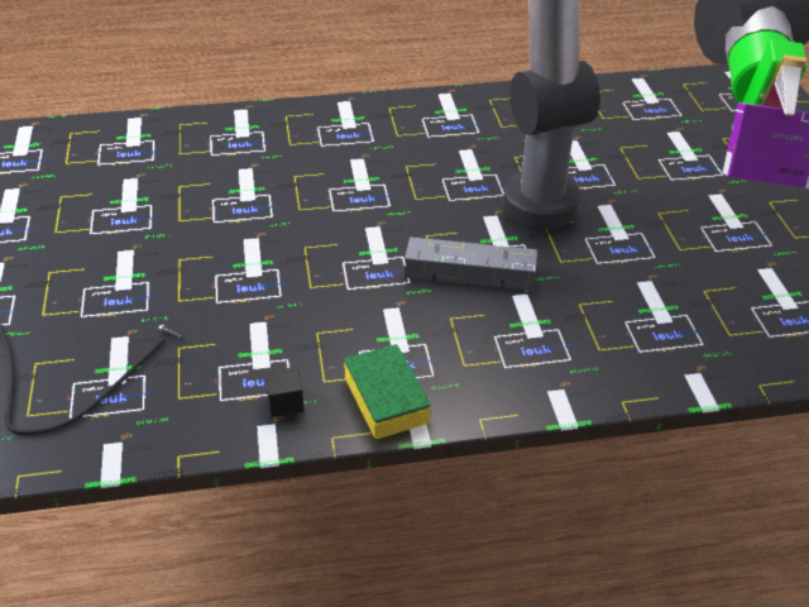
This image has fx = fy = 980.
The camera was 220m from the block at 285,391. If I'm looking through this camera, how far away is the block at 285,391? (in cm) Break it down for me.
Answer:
220m can't be right, so I'll go by the picture.
Physical size ≈ 3.8 cm
Opposite edges: (268, 394), (301, 388)
Size in the image = √((301 − 268)² + (394 − 388)²) = 34 px
Distance = focal length × physical size / size in the image = 980 × 3.8 / 34 = 109.5 cm
